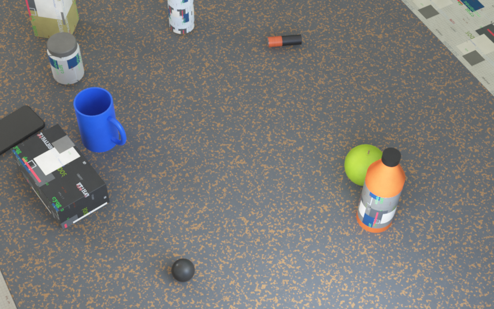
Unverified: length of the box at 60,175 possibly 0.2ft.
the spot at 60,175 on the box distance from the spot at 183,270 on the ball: 0.9ft
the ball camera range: 4.4ft
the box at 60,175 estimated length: 0.6ft
